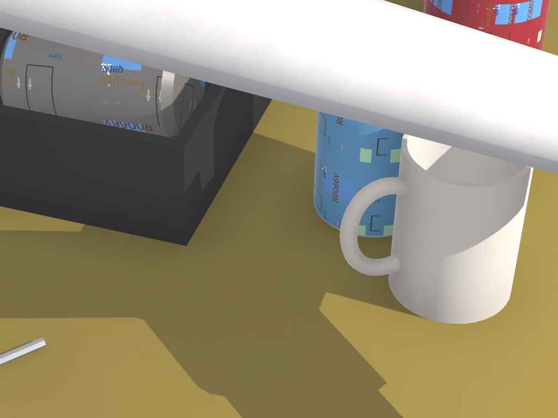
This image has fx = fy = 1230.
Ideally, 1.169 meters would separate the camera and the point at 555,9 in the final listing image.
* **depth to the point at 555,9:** 1.038 meters
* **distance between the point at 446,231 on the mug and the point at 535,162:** 0.139 meters
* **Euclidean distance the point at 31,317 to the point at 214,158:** 0.161 meters
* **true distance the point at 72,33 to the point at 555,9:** 0.673 meters
